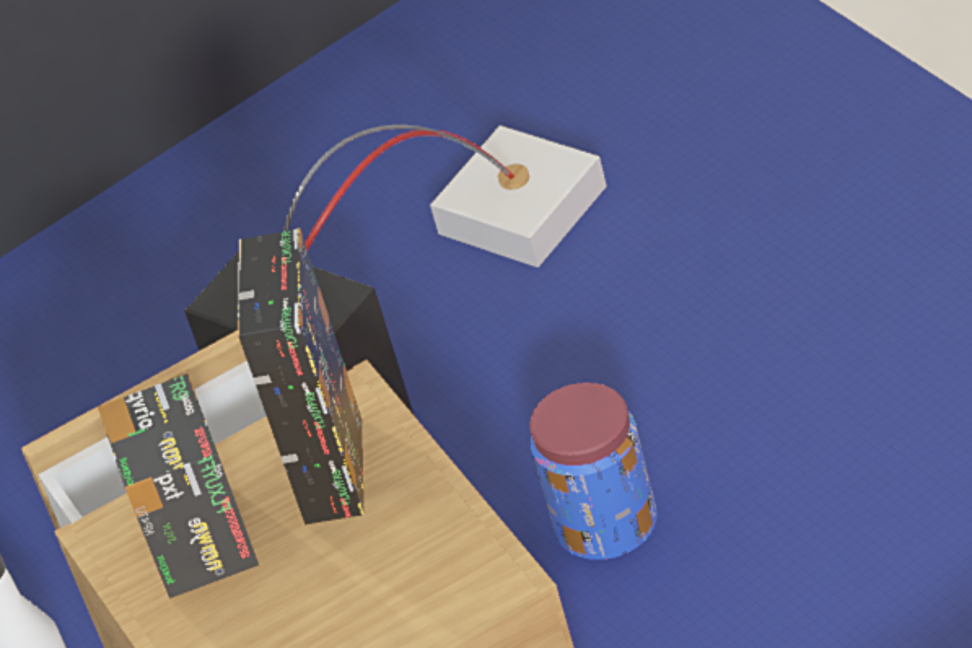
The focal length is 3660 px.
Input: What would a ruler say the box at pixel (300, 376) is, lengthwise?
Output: 0.2 meters
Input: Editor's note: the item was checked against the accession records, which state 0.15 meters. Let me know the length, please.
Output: 0.15 meters
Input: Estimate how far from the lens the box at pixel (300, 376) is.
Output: 1.74 meters
